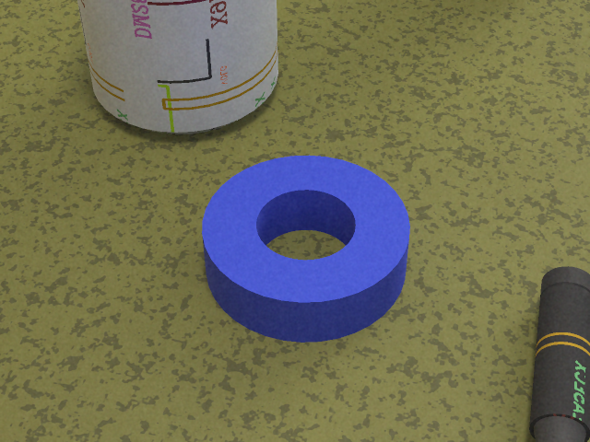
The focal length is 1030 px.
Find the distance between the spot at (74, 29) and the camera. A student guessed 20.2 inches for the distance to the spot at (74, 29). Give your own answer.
17.5 inches
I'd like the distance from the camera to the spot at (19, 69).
16.7 inches
